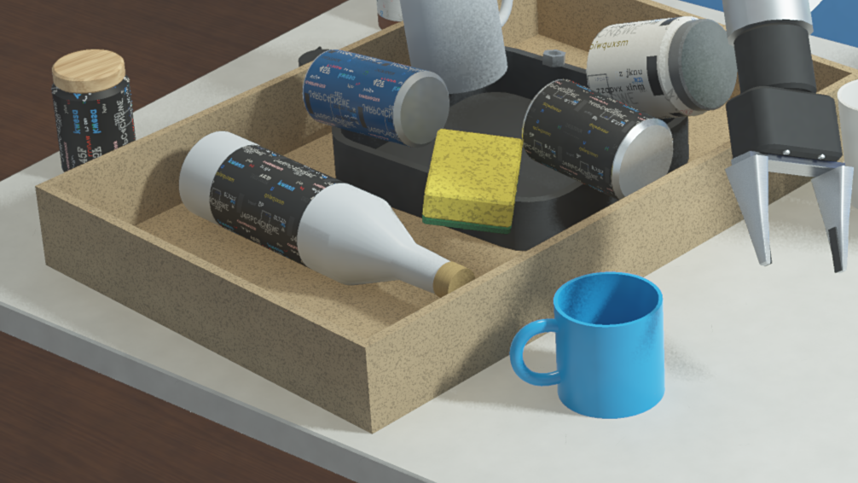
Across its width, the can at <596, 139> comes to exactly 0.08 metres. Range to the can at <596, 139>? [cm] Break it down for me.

Physical span ≈ 8.0 cm (from the question)
Edges: (579, 181), (615, 100)
Span in the image = √((615 - 579)² + (181 - 100)²) = 89 px
Focal length ≈ 2710 px
Distance from the camera = focal length × physical span / span in the image = 2710 × 8.0 / 89 = 243.6 cm
